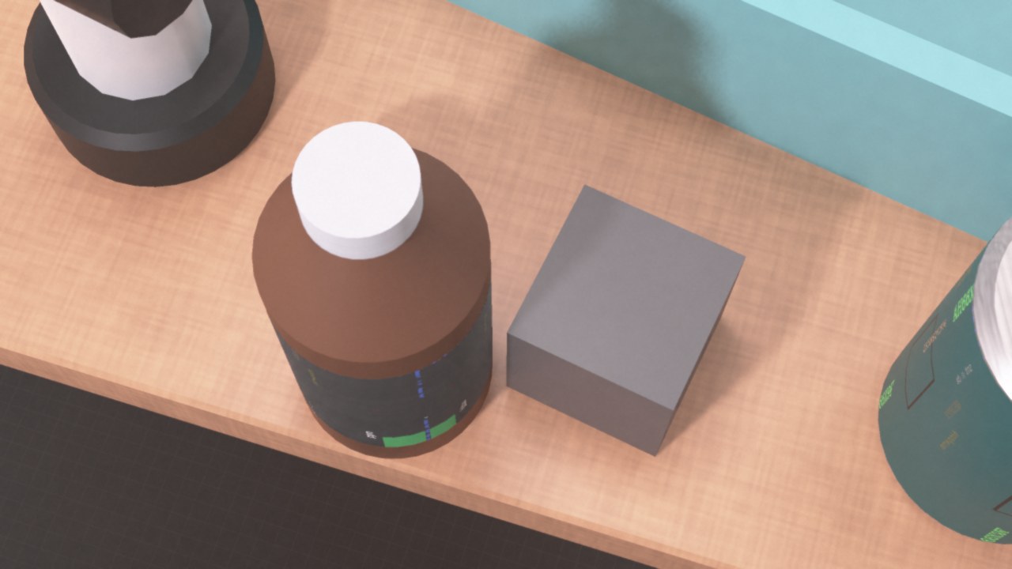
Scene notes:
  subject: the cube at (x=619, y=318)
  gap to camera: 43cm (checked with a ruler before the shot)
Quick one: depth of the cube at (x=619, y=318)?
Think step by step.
Depth = 43.0 cm (your figure)
Answer: 43.0 cm
